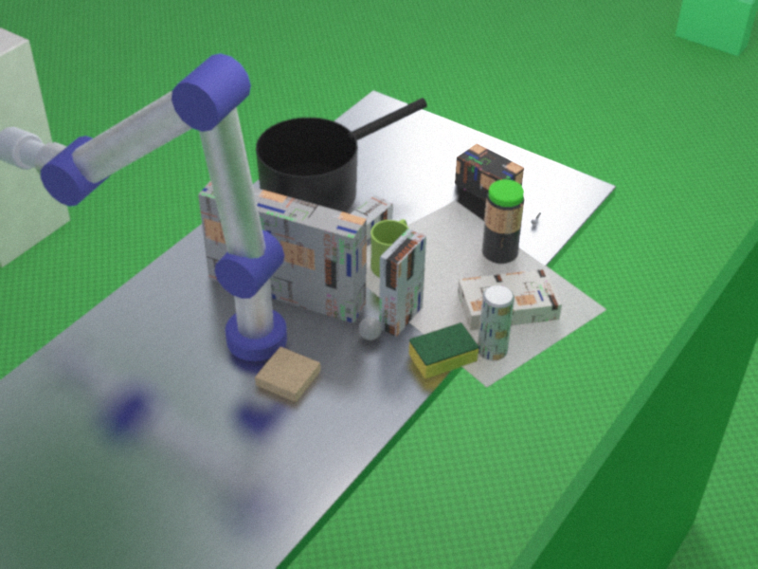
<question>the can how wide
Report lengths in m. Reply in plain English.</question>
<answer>It's about 0.05 m across.</answer>
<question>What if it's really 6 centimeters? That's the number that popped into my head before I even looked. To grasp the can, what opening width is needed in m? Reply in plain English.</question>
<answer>Maybe 0.05 m.</answer>
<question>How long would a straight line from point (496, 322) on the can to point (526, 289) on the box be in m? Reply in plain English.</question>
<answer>It's about 0.17 m.</answer>
